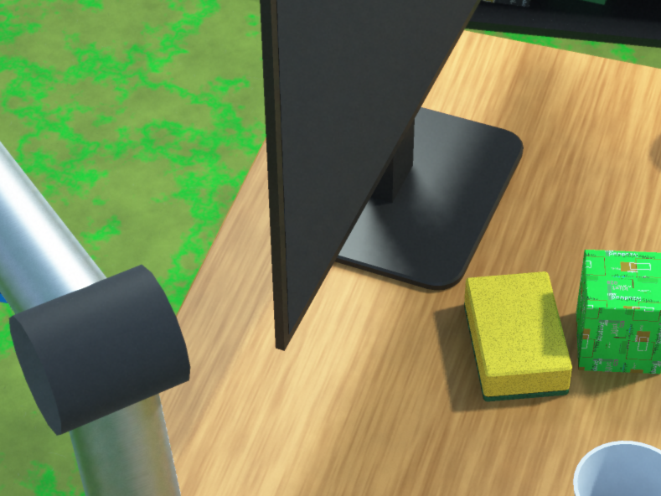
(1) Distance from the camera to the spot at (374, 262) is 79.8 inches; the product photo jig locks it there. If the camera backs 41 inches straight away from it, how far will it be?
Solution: Going by the figure you gave, it's 120.8 inches.
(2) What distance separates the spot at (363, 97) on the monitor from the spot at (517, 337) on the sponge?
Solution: It comes to 12.1 inches.
